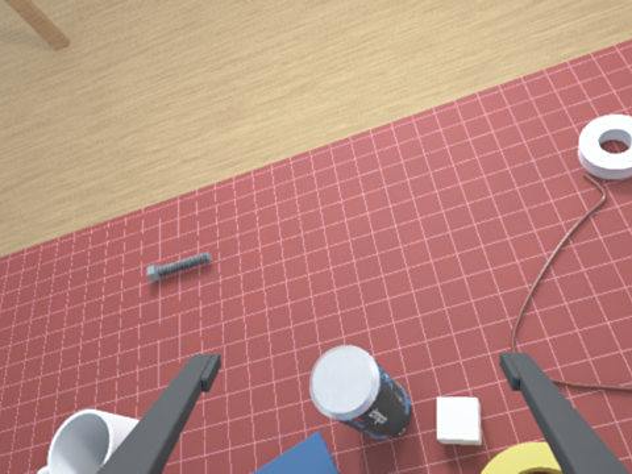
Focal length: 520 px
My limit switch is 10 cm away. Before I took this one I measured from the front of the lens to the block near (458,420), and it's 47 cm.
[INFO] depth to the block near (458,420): 47 cm
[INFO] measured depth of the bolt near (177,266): 69.7 cm
